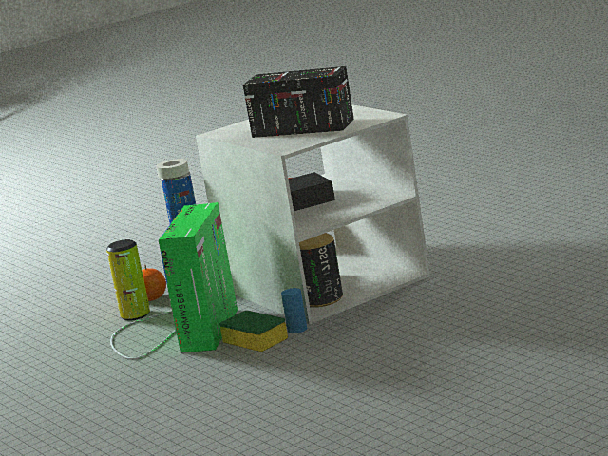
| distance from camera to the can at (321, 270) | 259cm |
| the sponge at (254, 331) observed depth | 247cm |
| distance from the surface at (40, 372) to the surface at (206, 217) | 37cm |
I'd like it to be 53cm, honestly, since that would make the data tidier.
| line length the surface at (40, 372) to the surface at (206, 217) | 37cm |
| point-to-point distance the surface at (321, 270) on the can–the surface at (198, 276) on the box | 23cm |
